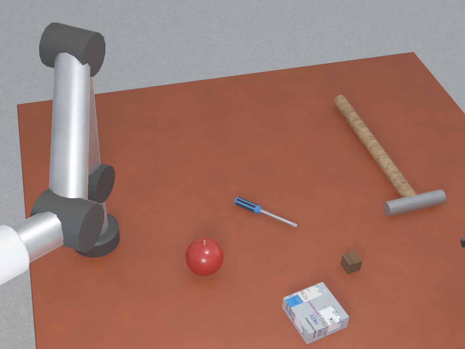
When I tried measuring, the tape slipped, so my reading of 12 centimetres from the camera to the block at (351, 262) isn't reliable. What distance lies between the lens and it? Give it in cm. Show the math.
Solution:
Real size ≈ 3.2 cm
Edge pixels: (342, 265), (360, 259)
Size in the image = sqrt((360 - 342)^2 + (265 - 259)^2) = 19 px
Focal length ≈ 710 px
Depth = focal length * real size / size in the image = 710 * 3.2 / 19 = 119.6 cm
